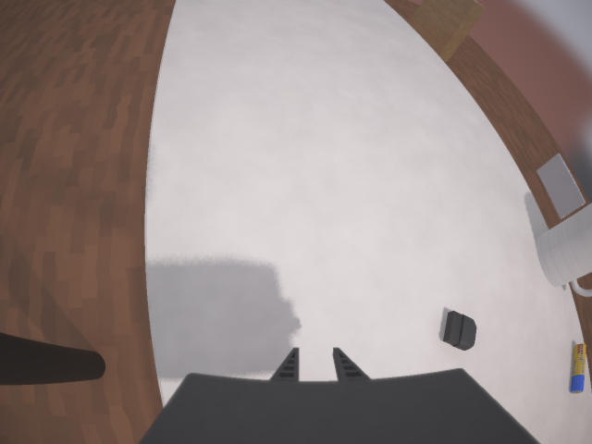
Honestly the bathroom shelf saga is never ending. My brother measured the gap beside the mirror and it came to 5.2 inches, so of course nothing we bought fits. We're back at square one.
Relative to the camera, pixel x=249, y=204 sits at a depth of 8.5 inches.
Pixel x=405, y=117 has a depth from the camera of 13.3 inches.
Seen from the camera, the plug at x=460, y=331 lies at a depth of 8.1 inches.
